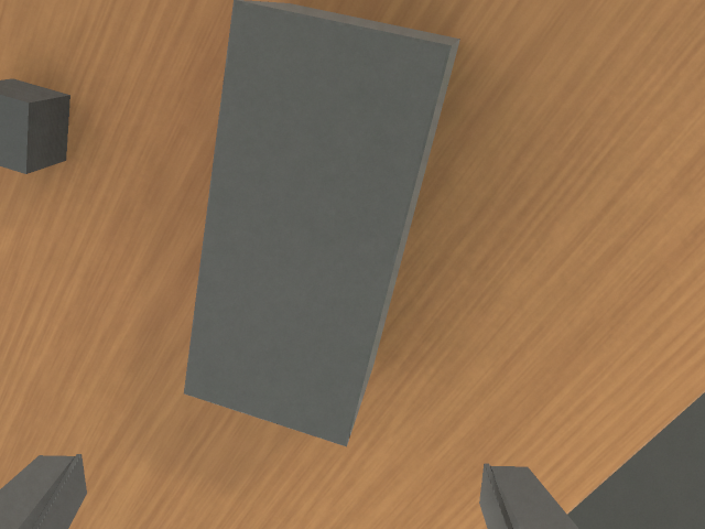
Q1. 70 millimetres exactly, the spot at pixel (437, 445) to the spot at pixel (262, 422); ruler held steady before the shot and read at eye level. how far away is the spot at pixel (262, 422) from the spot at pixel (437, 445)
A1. 70 millimetres

